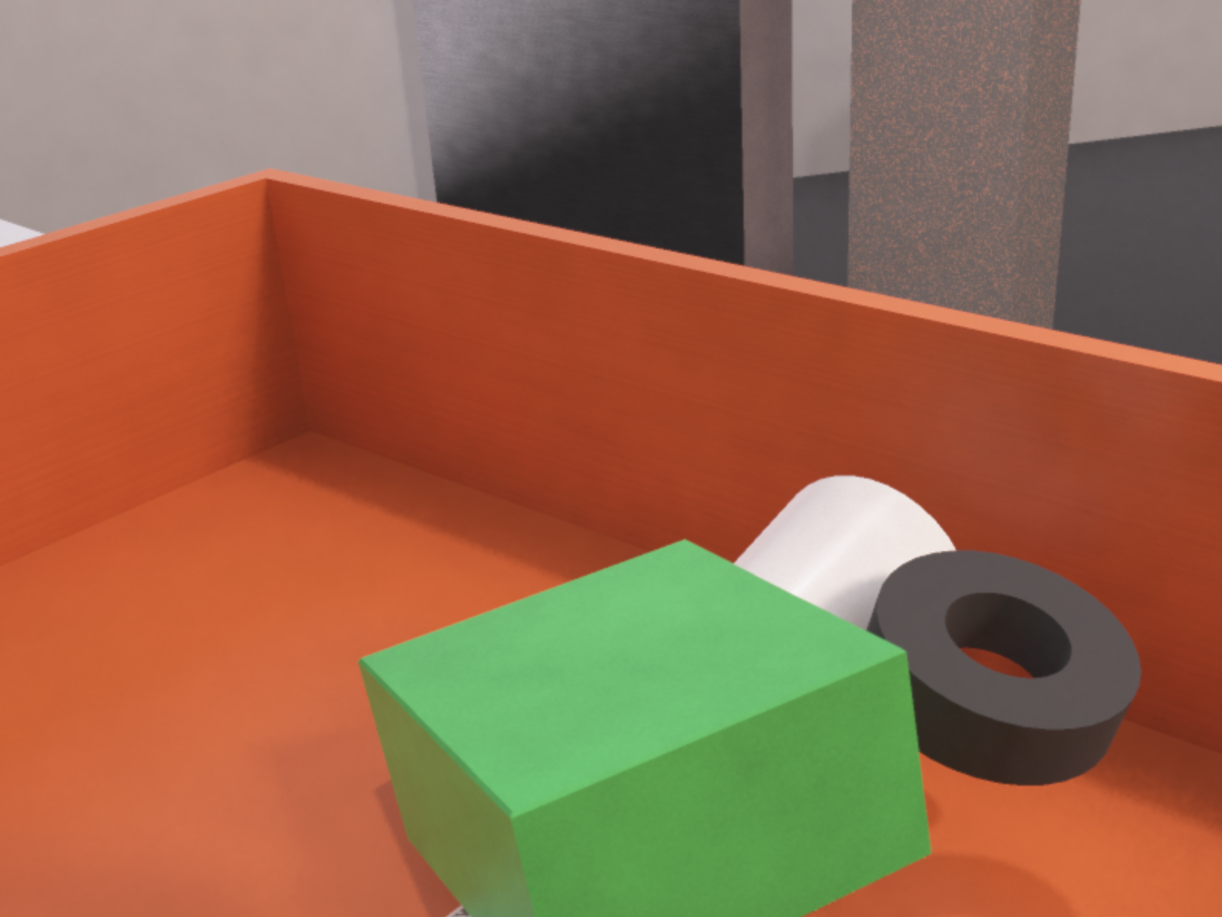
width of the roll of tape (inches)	2.5
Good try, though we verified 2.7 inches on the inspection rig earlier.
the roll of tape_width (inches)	2.7
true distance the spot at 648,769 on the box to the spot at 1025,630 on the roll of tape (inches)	7.1
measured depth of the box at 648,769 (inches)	11.3
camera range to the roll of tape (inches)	17
